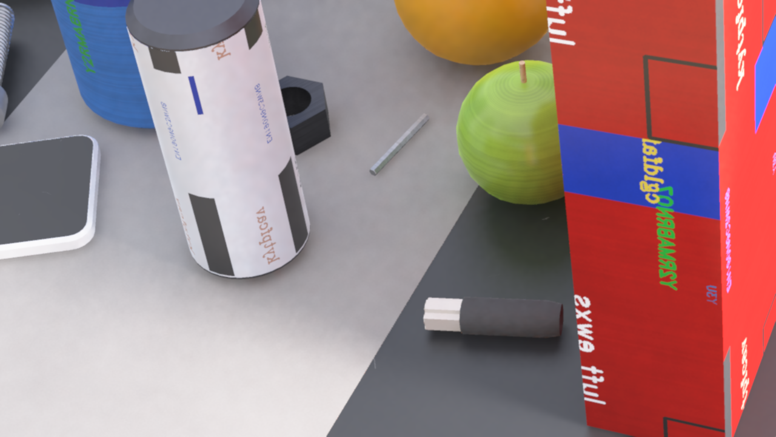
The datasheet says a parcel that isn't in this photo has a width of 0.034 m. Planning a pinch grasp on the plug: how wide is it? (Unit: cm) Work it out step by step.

Distance ~ 80.6 cm
Edge pixels: (492, 335), (494, 298)
Apparent span = sqrt((494 - 492)**2 + (335 - 298)**2) = 37 px
Focal length ~ 2000 px
Real span = distance * apparent span / focal length = 80.6 * 37 / 2000 = 1.5 cm
